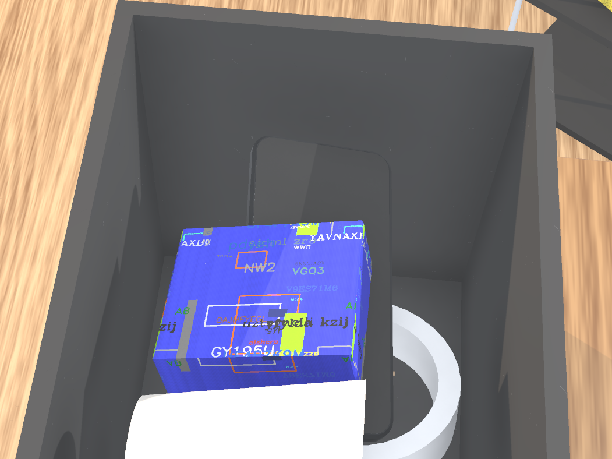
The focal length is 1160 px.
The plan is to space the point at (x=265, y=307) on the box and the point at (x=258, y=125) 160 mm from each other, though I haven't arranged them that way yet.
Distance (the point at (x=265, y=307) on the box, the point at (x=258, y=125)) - 133 mm.
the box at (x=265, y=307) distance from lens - 493 mm.
